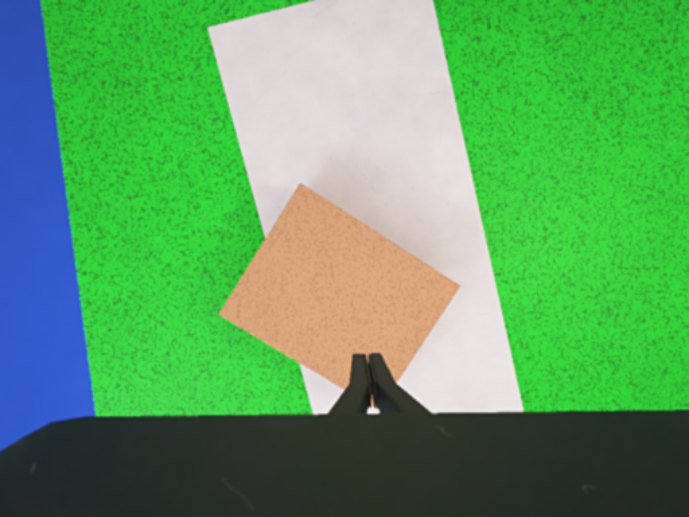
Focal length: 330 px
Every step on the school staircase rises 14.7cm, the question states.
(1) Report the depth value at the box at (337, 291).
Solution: 32.1cm.
